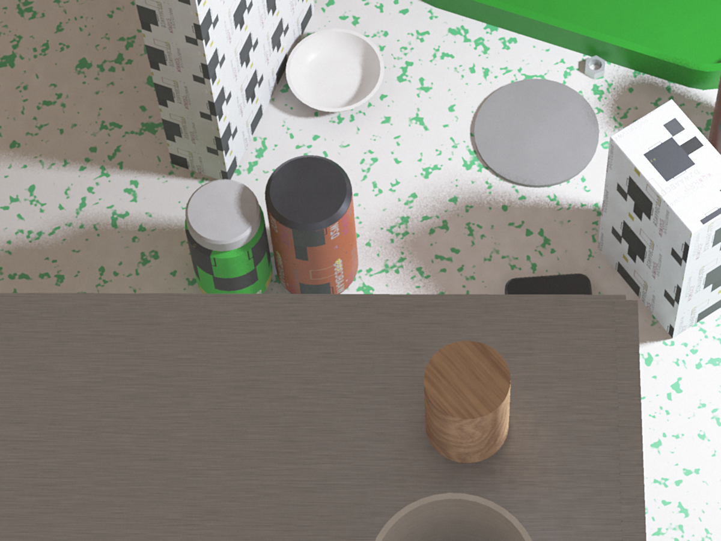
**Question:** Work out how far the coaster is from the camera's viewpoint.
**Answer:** 185.9 centimetres

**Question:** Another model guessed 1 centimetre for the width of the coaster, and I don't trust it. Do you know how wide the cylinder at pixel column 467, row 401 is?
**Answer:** 4.3 centimetres

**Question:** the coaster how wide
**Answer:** 10.1 centimetres

